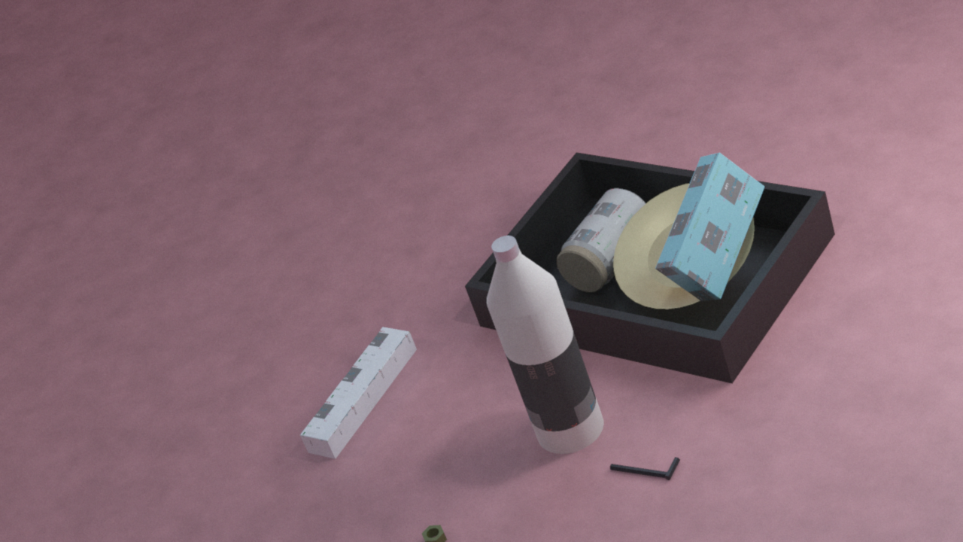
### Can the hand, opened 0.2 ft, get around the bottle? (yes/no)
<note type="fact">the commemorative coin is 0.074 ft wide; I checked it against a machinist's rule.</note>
No

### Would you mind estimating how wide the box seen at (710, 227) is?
0.3 ft

